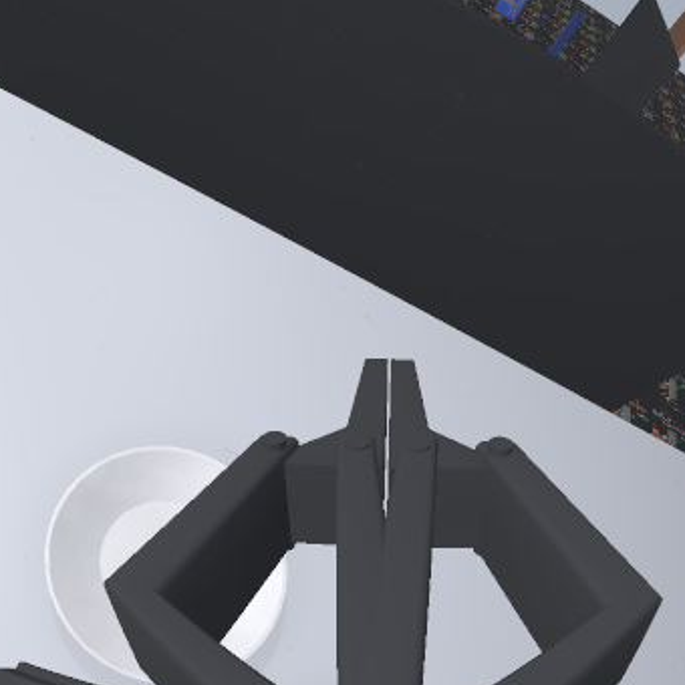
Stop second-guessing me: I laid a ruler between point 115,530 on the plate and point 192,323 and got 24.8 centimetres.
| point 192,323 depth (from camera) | 61.3 centimetres |
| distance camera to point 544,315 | 102 centimetres |
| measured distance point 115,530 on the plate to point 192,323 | 24.8 centimetres |
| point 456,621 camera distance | 54.3 centimetres |
